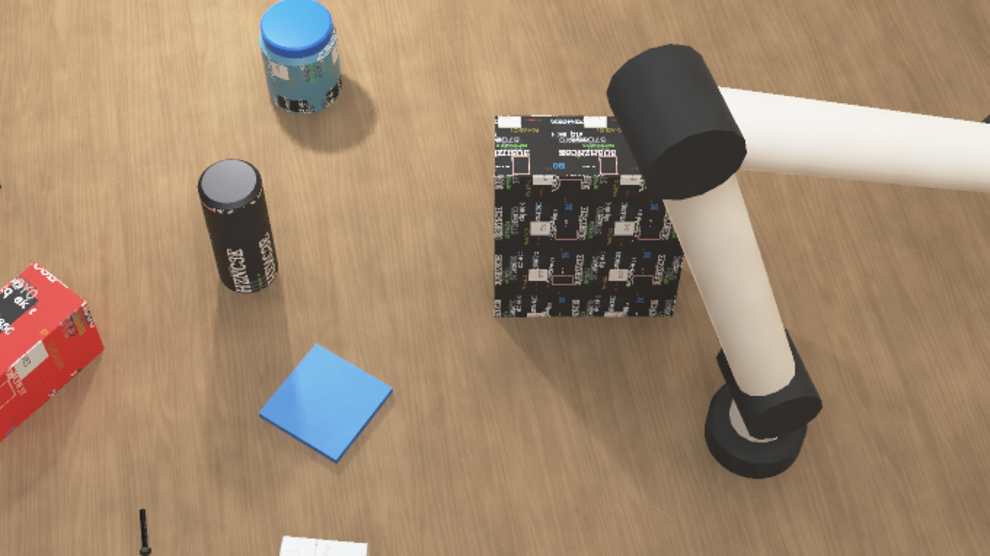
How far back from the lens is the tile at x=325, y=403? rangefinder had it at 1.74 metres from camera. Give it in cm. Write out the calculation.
Distance from the camera = 174.0 cm (as stated)
Answer: 174.0 cm
